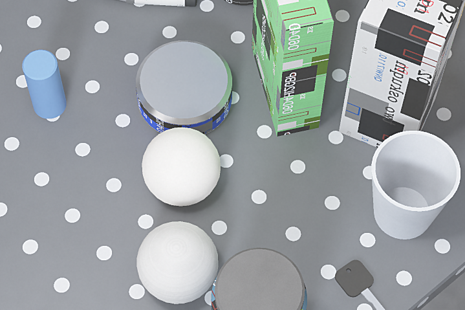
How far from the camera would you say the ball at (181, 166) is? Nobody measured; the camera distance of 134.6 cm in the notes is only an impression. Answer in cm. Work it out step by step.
Real size ≈ 6.5 cm
Endpoints: (142, 166), (220, 166)
Size in pixels = 220 − 142 = 78 px
Focal length ≈ 1290 px
Depth = focal length × real size / size in pixels = 1290 × 6.5 / 78 = 107.5 cm
